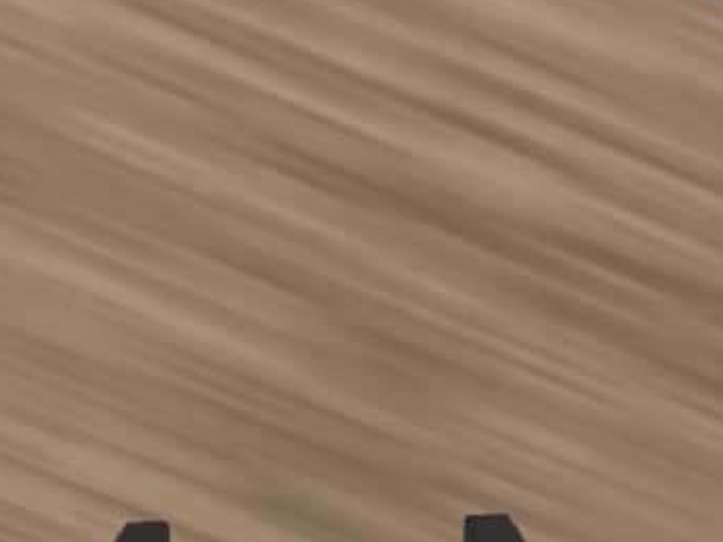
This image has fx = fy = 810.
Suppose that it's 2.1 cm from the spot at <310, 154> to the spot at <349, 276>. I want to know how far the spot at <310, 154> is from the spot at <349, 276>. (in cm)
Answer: 2.1
